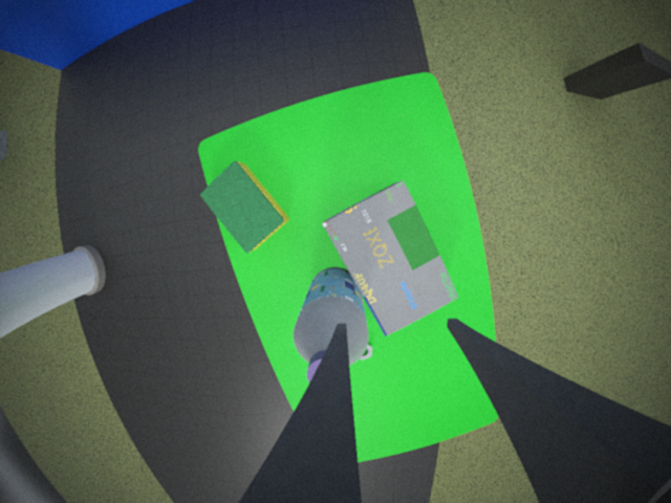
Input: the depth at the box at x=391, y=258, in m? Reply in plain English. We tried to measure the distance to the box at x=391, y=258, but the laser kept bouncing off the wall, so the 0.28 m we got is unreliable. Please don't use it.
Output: Roughly 0.328 m.
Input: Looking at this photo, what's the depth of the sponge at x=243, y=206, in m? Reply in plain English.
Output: Estimated at 0.348 m.
